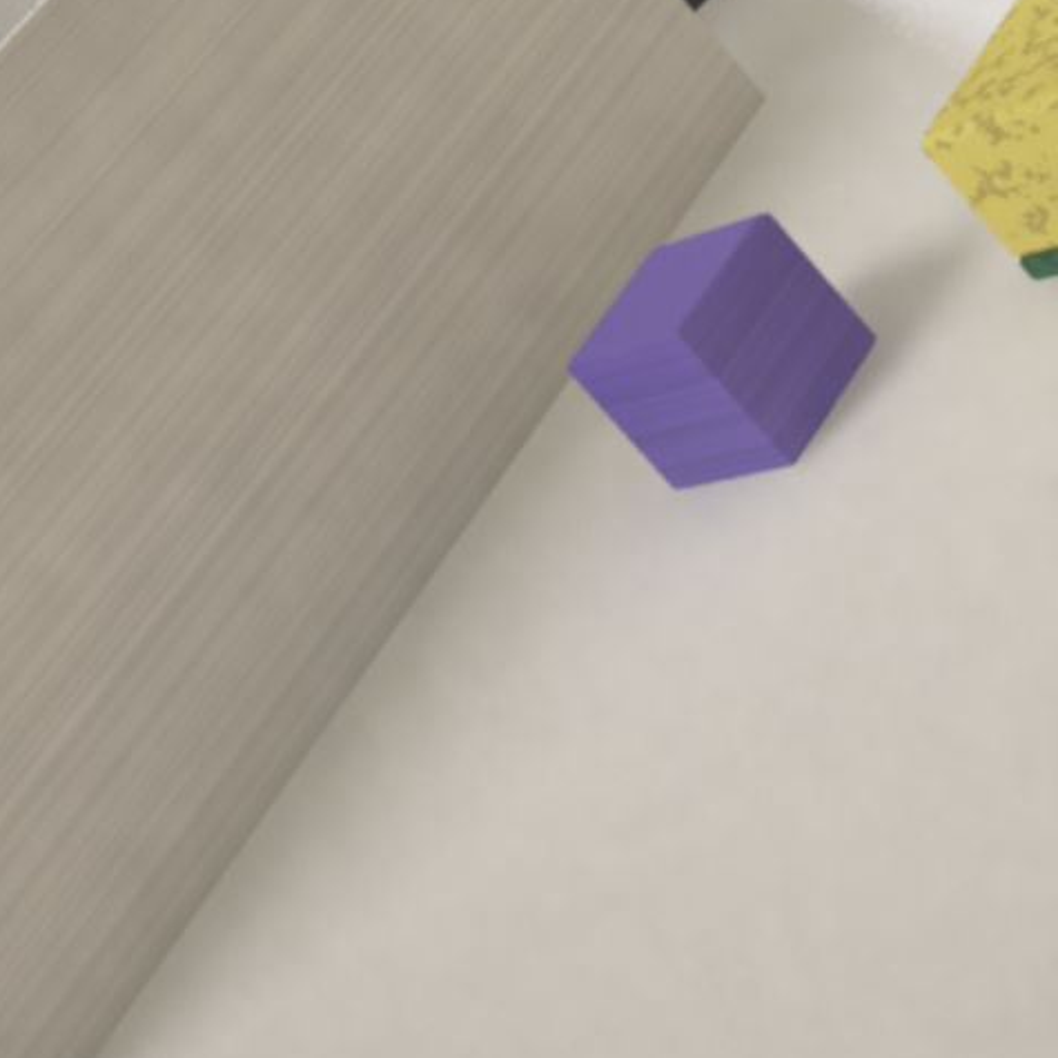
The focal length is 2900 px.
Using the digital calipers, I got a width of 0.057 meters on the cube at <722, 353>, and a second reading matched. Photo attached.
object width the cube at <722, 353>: 0.057 meters.
